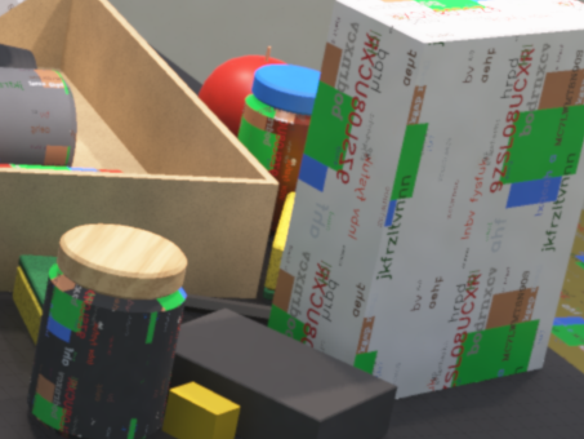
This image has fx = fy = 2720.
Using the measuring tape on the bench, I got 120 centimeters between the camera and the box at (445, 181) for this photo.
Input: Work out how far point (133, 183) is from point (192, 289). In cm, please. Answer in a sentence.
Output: A string stretched from point (133, 183) to point (192, 289) would measure 7 centimeters.
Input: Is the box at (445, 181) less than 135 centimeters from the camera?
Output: Yes
